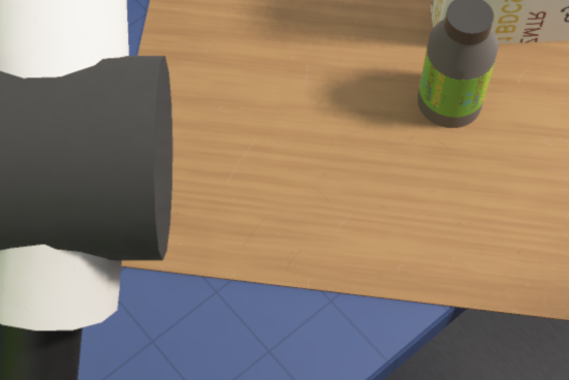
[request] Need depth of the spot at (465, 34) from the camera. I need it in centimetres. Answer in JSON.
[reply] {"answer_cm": 74.3}
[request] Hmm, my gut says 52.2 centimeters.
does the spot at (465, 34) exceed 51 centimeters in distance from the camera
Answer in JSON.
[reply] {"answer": true}
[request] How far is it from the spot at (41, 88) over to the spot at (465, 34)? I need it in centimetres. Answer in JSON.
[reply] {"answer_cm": 33.9}
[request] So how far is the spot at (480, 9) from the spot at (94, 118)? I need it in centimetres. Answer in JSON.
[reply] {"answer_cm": 34.7}
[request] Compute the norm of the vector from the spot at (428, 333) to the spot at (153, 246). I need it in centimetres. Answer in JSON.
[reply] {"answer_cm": 30.5}
